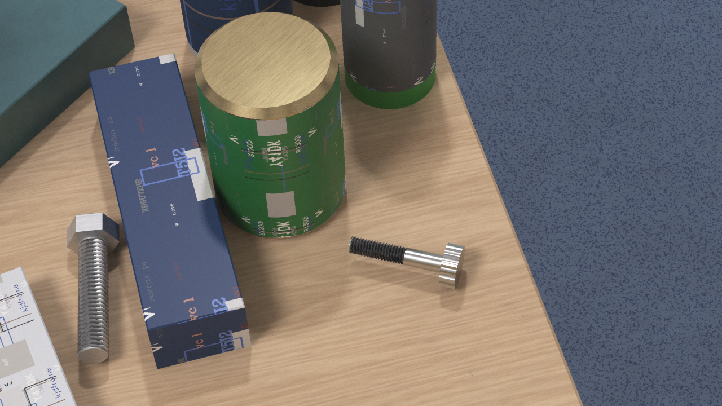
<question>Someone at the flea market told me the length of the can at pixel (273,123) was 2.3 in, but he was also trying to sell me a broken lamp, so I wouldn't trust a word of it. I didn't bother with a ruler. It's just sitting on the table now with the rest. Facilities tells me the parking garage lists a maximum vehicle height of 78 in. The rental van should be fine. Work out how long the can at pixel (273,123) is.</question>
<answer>5 in</answer>
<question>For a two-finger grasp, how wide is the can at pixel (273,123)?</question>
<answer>2.8 in</answer>
